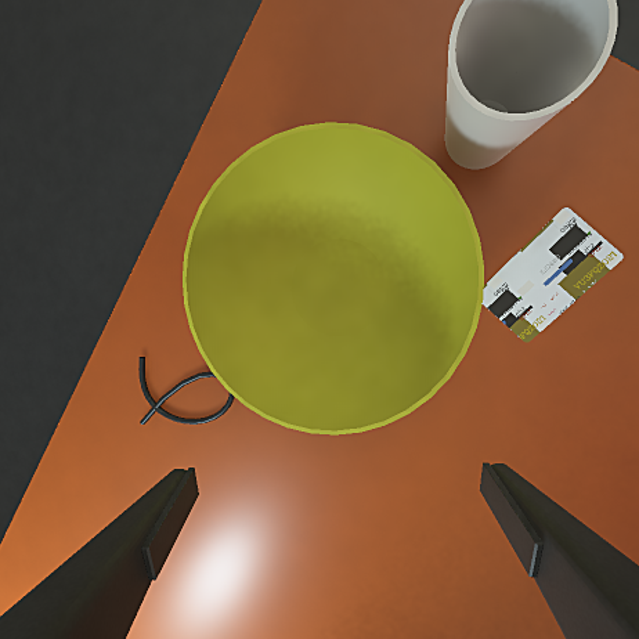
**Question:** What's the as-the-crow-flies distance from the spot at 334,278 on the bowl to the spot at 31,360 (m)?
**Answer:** 1.343 m

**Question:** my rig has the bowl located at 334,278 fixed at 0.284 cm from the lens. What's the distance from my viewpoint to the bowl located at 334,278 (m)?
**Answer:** That 0.284 cm doesn't fit this picture. I'd estimate 0.284 m.

